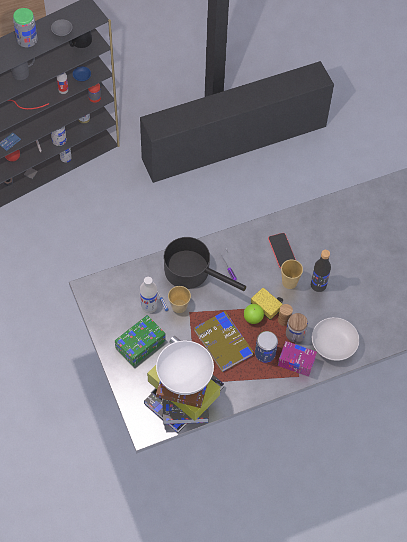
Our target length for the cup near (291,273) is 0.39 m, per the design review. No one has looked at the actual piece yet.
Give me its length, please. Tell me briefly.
I make the cup near (291,273) about 0.11 m.
